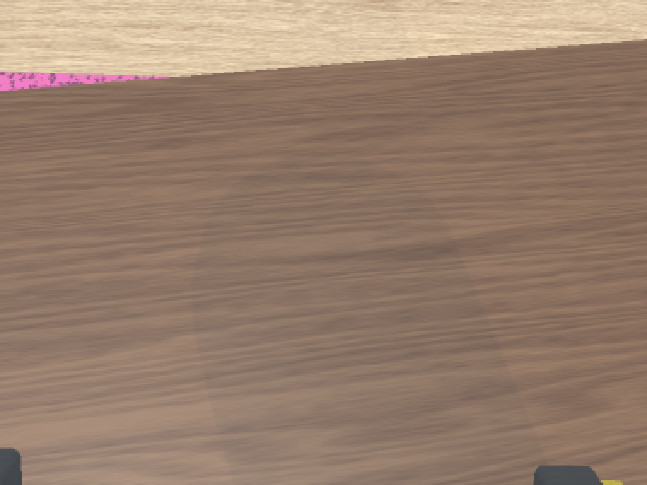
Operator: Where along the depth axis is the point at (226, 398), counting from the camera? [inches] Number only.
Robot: 9.9
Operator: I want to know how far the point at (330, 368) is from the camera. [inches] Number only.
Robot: 10.3
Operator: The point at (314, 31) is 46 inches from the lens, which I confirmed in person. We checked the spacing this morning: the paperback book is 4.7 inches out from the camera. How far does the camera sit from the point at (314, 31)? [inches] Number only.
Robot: 46
